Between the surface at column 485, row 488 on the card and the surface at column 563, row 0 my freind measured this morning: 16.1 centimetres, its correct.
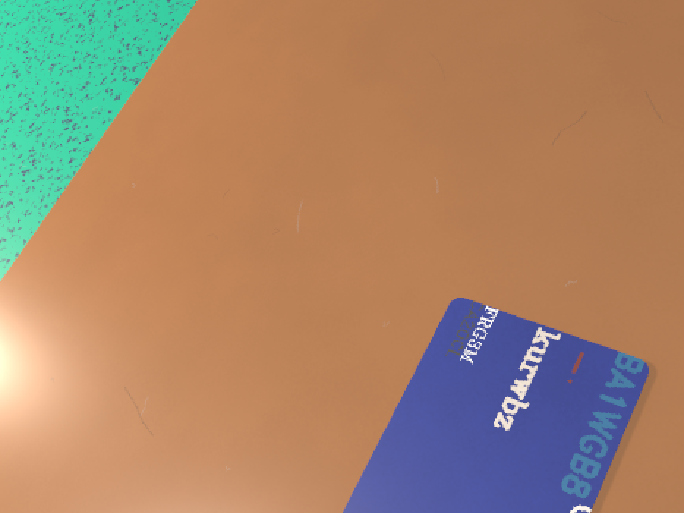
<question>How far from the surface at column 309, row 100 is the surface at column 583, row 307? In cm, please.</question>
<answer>12.6 centimetres</answer>
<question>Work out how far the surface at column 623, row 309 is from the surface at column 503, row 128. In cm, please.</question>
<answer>7.1 centimetres</answer>
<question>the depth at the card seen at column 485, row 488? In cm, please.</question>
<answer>15.8 centimetres</answer>
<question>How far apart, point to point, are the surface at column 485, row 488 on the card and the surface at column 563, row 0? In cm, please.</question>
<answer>16.1 centimetres</answer>
